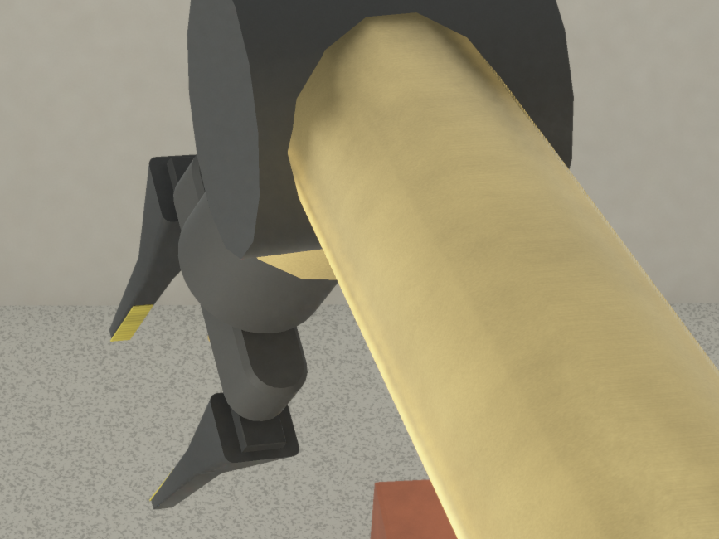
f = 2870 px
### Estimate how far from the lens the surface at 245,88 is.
38.9 in

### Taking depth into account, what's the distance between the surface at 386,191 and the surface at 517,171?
1.7 in

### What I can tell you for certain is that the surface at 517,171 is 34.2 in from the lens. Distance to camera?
34.2 in

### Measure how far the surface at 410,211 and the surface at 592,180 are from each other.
102.6 in

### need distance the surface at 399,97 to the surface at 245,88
3.6 in

